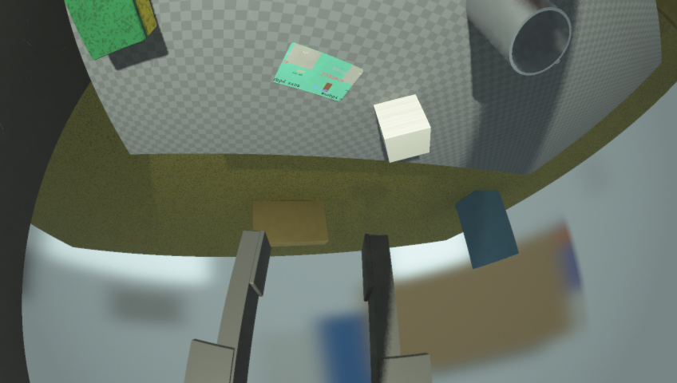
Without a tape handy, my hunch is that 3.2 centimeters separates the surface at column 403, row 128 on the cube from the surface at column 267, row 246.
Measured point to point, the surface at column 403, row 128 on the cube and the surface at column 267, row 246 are 21.8 centimeters apart.
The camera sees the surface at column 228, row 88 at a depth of 23.7 centimeters.
